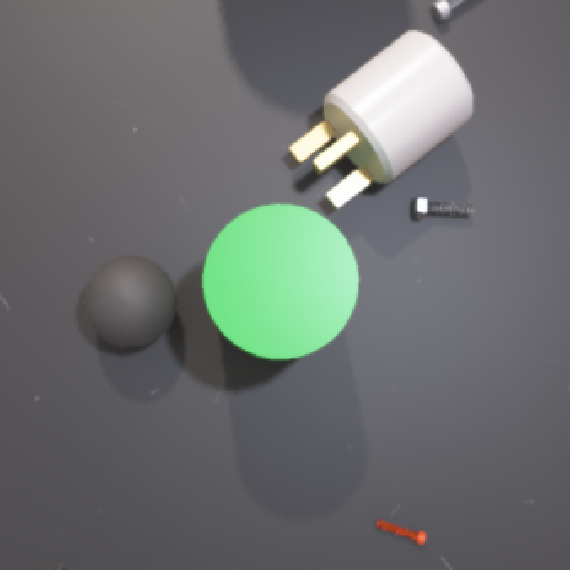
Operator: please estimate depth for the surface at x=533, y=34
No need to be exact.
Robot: 32 centimetres.
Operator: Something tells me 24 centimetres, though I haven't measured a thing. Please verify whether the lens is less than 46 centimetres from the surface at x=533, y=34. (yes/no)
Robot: Yes.
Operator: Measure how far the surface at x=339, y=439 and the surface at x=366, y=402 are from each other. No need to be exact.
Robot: 2 centimetres.
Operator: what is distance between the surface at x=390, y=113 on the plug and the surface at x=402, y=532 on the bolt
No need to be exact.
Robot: 15 centimetres.
